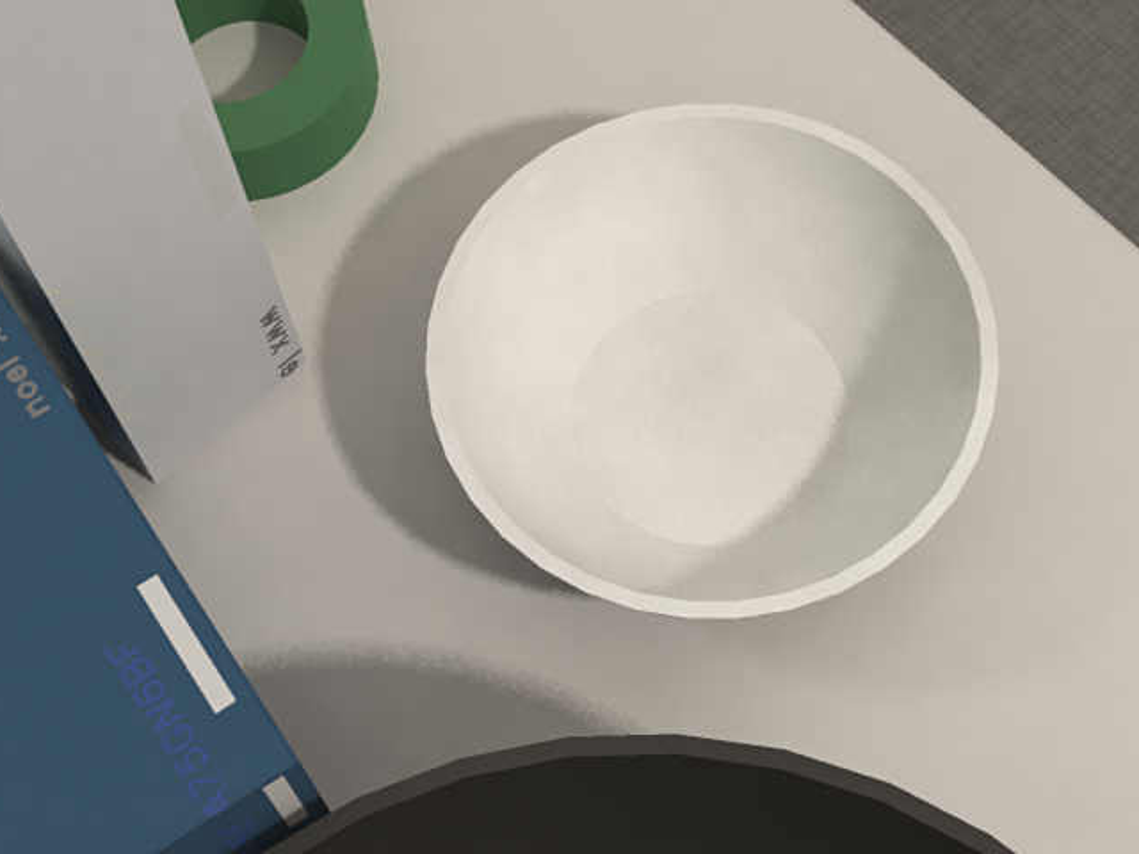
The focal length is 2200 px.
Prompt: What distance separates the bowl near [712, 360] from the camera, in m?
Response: 0.422 m

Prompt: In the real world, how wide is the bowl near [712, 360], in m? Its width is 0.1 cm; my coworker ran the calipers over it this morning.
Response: That 0.1 cm doesn't fit this picture. I'd estimate 0.101 m.

